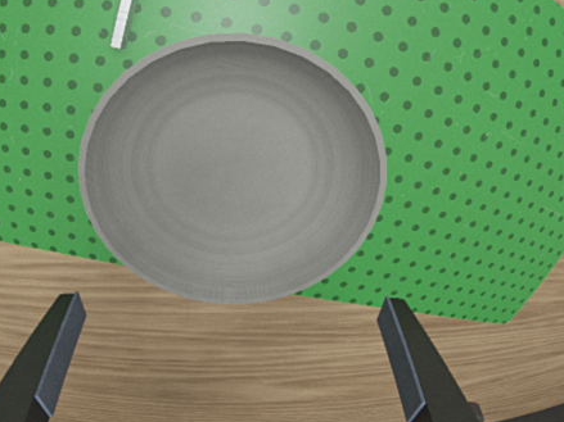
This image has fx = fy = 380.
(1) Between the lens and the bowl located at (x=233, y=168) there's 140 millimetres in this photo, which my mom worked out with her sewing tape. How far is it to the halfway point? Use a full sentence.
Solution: That comes to 70 millimetres.
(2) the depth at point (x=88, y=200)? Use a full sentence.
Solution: Along the camera's viewing axis, point (x=88, y=200) is 120 millimetres out.
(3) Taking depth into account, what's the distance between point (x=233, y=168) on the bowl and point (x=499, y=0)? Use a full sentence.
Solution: Between point (x=233, y=168) on the bowl and point (x=499, y=0), the distance is 122 millimetres.
